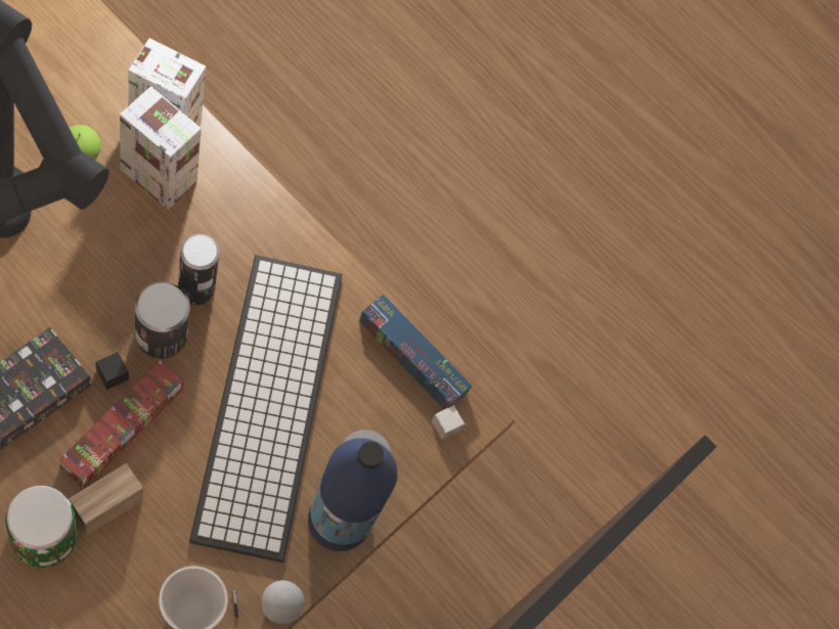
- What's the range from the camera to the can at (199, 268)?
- 2.1 metres
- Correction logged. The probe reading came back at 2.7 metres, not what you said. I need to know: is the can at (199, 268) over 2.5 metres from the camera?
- yes
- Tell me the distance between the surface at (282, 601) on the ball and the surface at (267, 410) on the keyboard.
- 0.4 metres
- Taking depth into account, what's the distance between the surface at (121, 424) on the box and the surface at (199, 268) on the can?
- 0.3 metres
